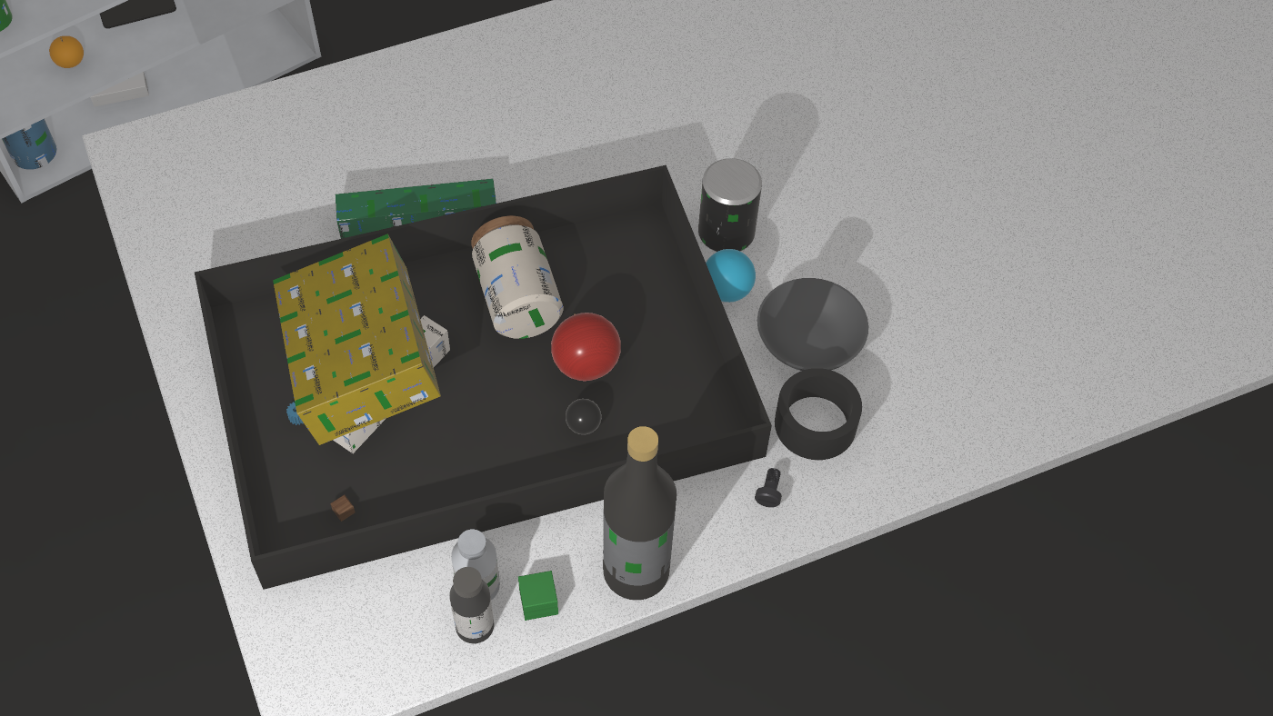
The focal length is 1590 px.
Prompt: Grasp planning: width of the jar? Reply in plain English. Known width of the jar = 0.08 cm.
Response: About 0.08 meters, going by the photo. Is 0.08 cm a typo?

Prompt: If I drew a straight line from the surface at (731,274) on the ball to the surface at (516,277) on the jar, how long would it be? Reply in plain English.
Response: Approximately 0.27 meters.

